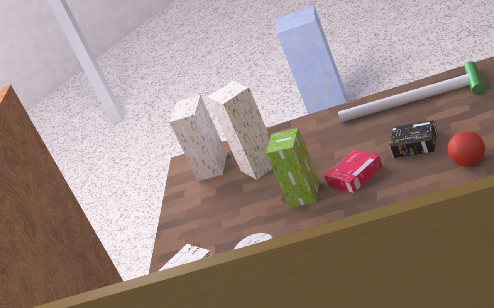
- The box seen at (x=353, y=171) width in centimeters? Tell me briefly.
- Around 10 centimetres across.
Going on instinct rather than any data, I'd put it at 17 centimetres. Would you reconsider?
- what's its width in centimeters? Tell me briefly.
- Somewhere near 10 centimetres.
